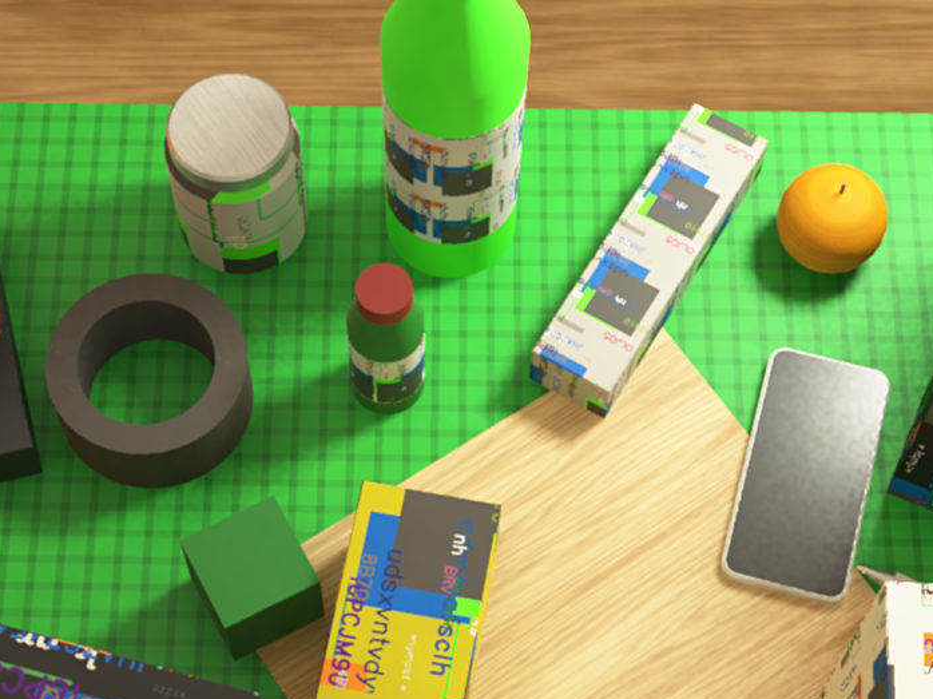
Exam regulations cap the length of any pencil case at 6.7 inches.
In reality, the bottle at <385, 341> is 1.6 inches wide.
